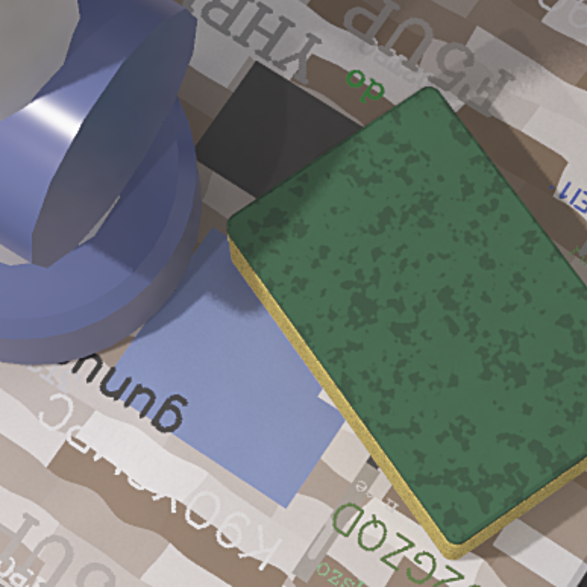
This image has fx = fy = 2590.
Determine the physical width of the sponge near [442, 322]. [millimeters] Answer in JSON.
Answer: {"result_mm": 65}
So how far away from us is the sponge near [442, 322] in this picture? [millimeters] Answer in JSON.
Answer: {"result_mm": 618}
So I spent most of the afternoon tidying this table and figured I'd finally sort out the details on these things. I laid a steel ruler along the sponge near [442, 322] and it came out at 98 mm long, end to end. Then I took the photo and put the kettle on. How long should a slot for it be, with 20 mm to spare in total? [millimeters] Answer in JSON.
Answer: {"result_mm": 118}
